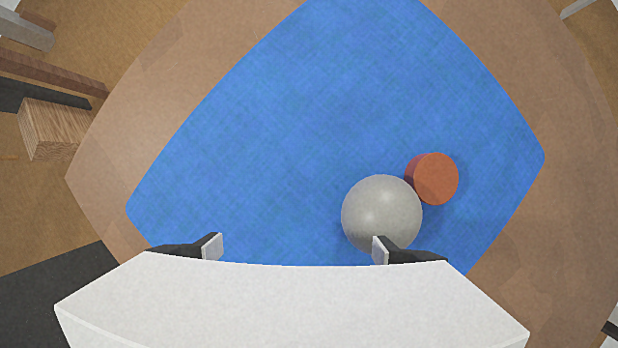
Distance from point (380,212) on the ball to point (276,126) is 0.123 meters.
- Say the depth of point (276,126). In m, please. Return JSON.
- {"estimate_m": 0.231}
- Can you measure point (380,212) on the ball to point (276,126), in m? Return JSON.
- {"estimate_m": 0.123}
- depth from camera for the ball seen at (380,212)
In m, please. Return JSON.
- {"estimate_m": 0.167}
